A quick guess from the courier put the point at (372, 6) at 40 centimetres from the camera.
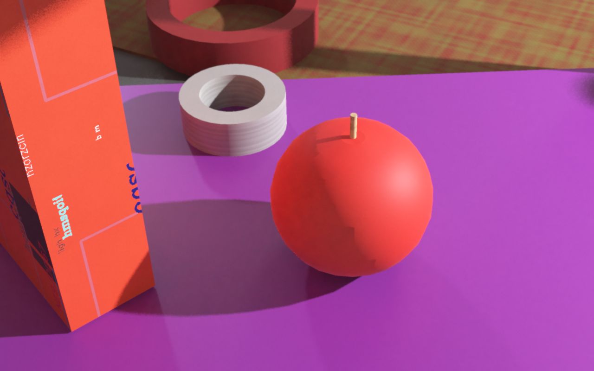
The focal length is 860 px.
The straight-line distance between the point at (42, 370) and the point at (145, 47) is 24.7 centimetres.
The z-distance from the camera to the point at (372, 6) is 54.5 centimetres.
